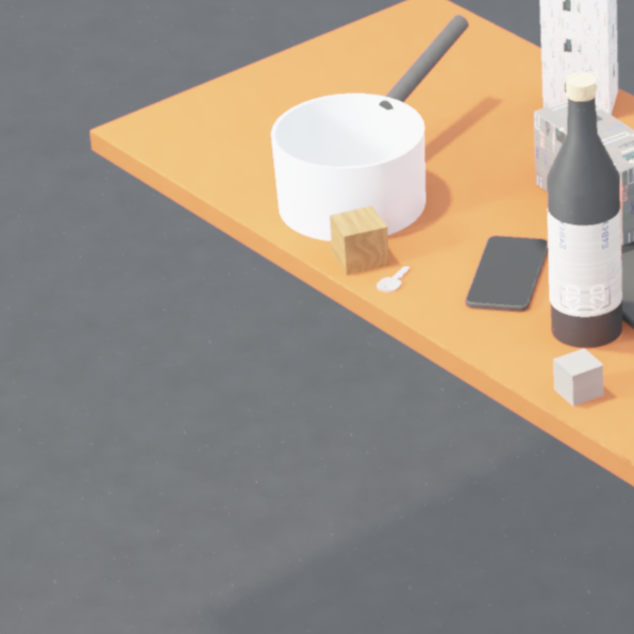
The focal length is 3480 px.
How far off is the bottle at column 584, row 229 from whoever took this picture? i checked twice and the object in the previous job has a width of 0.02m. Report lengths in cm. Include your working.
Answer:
Physical span ≈ 7.4 cm
Opposite edges: (548, 211), (619, 209)
Span in the image = √((619 − 548)² + (211 − 209)²) = 71 px
Depth = focal length × physical span ÷ span in the image = 3480 × 7.4 ÷ 71 = 362.7 cm
